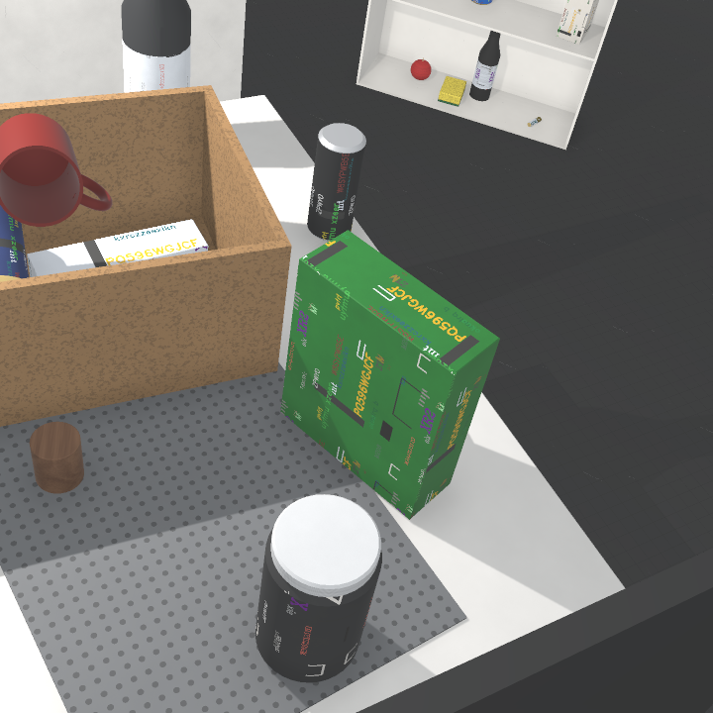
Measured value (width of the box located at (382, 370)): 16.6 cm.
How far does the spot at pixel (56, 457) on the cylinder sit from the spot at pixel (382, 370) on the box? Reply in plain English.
I get 25.4 cm.
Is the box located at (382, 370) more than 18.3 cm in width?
No
